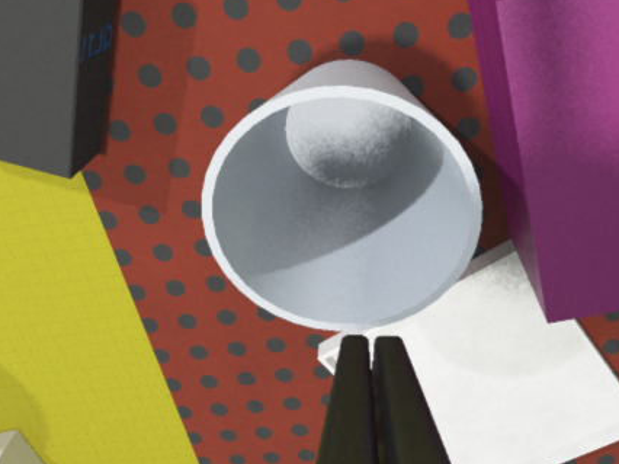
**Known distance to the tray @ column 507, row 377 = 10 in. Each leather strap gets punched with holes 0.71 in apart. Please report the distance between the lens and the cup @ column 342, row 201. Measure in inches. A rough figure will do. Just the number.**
8

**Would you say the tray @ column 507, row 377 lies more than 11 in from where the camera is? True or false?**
False

